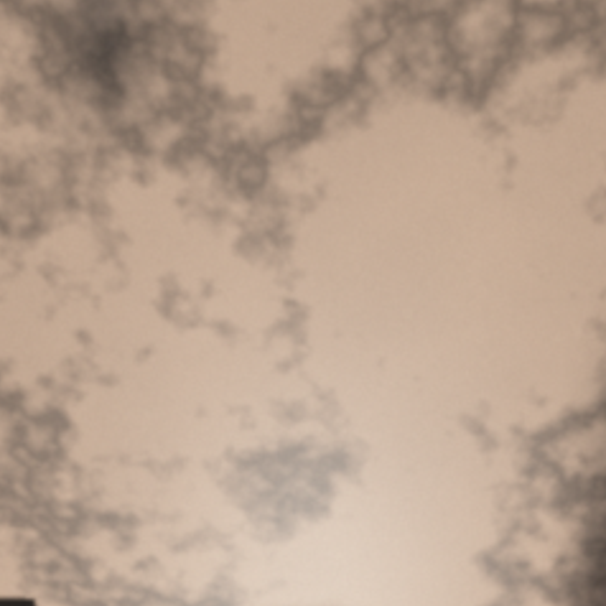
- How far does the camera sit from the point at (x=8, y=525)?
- Its depth is about 20 cm.
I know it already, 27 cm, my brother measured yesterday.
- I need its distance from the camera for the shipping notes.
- The answer is 27 cm.
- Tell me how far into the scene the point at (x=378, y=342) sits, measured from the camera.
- 23 cm.
